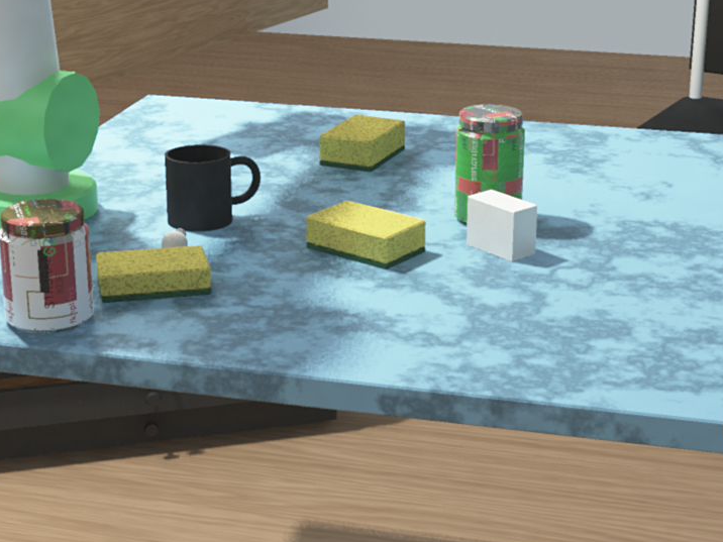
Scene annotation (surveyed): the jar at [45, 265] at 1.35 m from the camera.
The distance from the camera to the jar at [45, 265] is 1.35 m.
